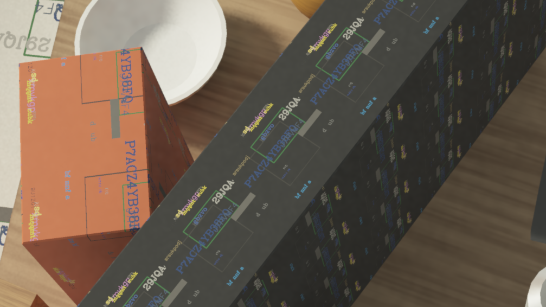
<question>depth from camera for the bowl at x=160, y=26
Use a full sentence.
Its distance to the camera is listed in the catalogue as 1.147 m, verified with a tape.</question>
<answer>The camera is separated from the bowl at x=160, y=26 by 1.147 m.</answer>
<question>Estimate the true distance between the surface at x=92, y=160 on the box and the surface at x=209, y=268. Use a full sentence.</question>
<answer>As the crow flies, the surface at x=92, y=160 on the box to the surface at x=209, y=268 is 0.12 m.</answer>
